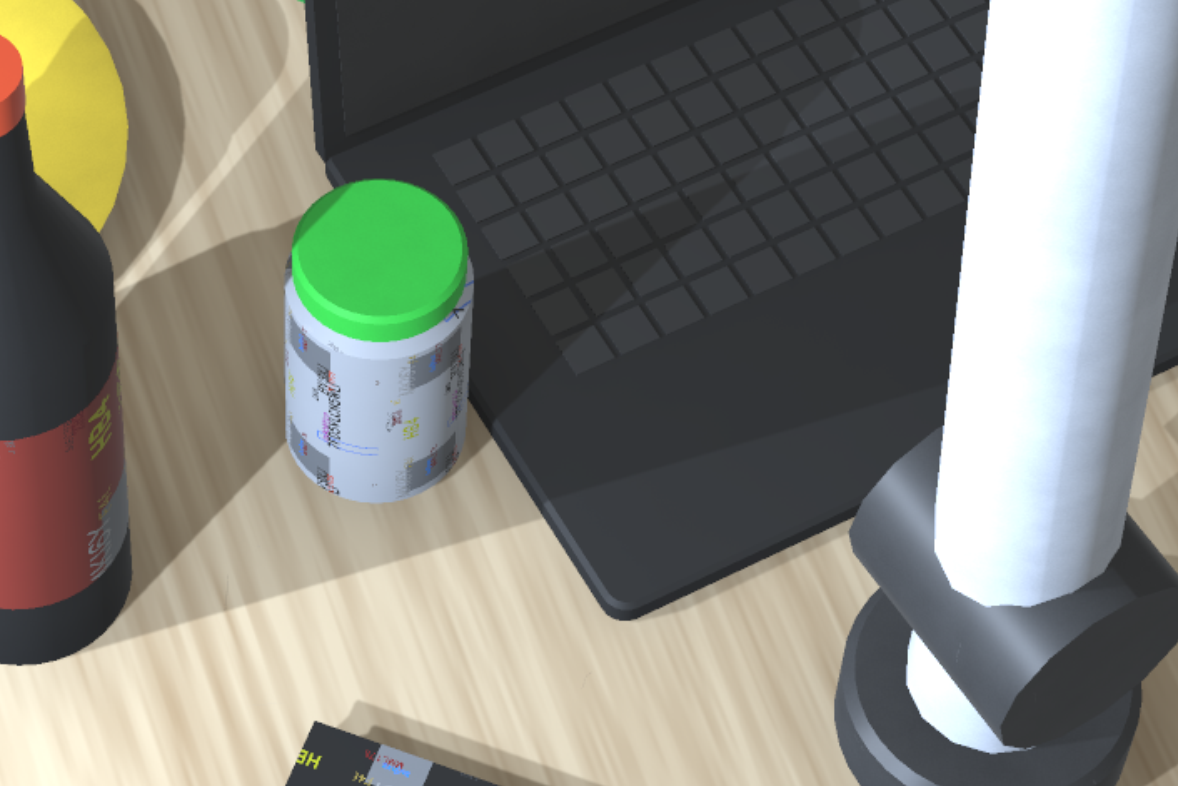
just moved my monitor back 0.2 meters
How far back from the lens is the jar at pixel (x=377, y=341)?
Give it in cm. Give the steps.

Real span ≈ 6.3 cm
Edge pixels: (286, 341), (469, 341)
Span in the image = 469 - 286 = 183 px
Focal length ≈ 4510 px
Depth = focal length × real span / span in the image = 4510 × 6.3 / 183 = 155.3 cm
